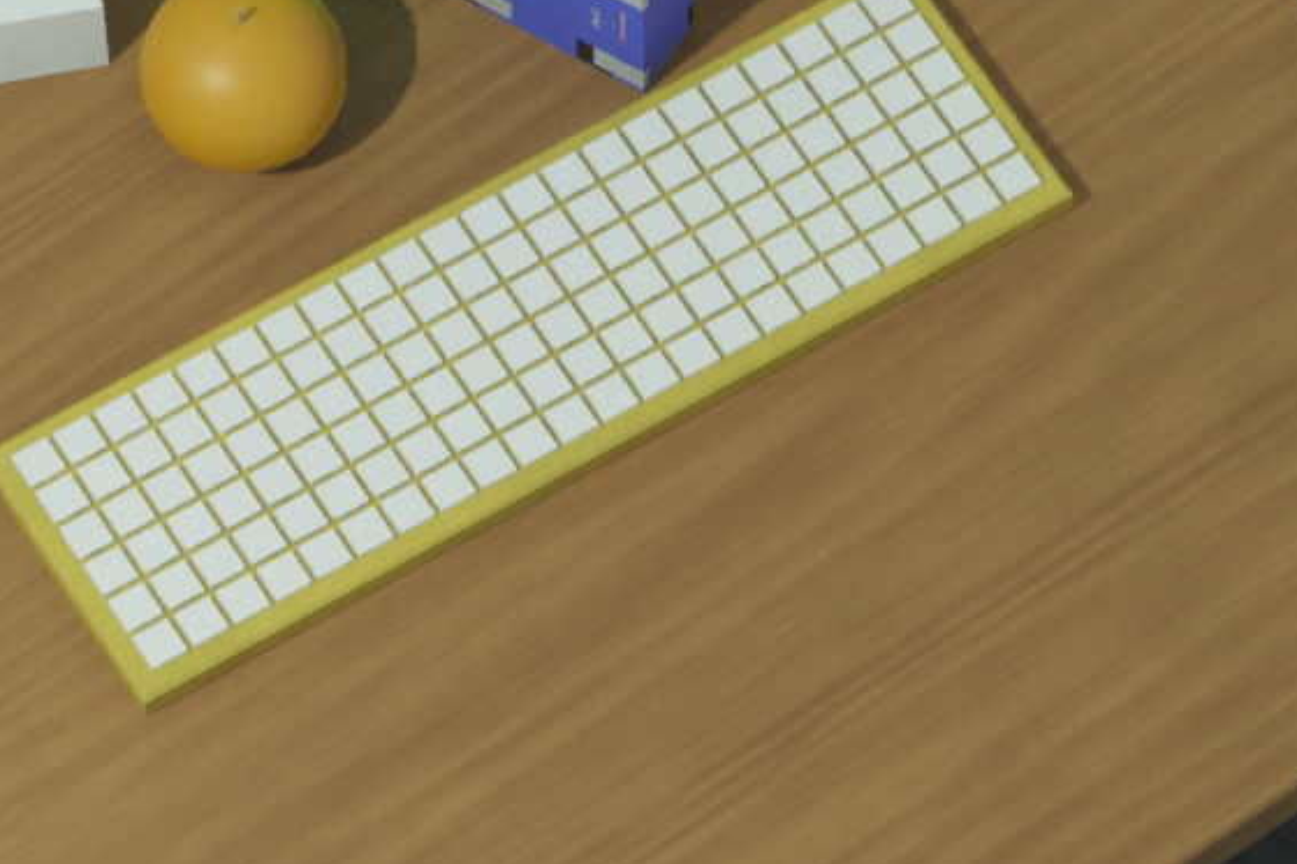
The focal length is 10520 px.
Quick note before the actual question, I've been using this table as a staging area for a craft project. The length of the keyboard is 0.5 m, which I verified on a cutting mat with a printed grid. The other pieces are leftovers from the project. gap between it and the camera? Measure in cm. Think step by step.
Real size ≈ 50.0 cm (your figure)
Endpoints: (60, 586), (989, 79)
Apparent size = √((989 - 60)² + (586 - 79)²) = 1058 px
Distance from the camera = focal length × real size / apparent size = 10520 × 50.0 / 1058 = 497.2 cm
